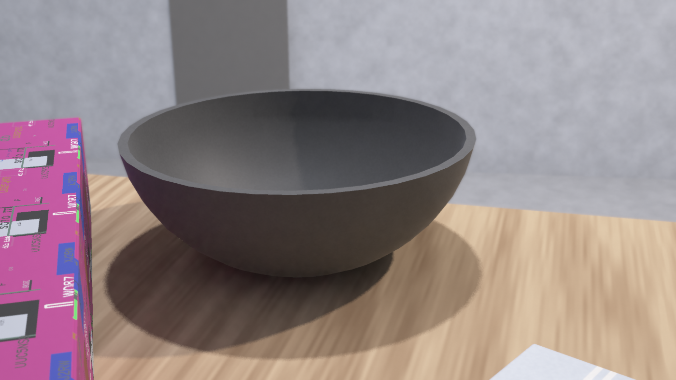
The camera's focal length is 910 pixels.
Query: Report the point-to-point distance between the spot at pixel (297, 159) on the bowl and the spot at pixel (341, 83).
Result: approx. 2327 mm
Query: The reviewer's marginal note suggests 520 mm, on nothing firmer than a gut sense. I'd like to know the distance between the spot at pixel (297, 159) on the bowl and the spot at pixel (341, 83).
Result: approx. 2327 mm
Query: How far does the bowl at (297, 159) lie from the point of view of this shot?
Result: approx. 331 mm
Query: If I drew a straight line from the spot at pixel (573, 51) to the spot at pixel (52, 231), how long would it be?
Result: approx. 2439 mm
